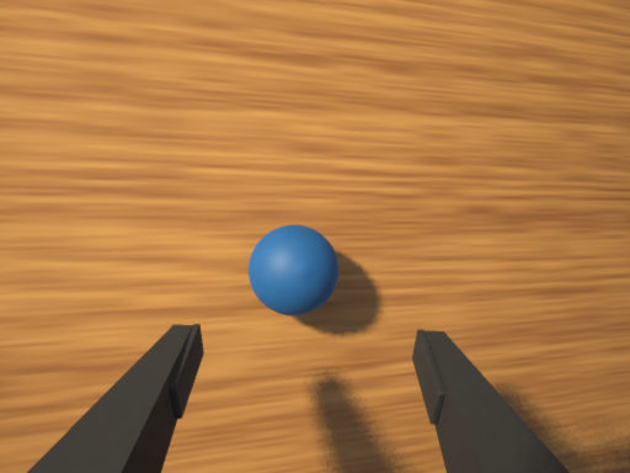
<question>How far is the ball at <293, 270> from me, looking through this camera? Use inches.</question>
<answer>7</answer>
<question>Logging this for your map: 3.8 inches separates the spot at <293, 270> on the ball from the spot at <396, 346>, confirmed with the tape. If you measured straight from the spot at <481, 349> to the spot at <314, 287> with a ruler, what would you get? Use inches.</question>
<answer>5.3</answer>
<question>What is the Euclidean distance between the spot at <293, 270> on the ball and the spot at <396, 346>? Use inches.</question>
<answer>3.8</answer>
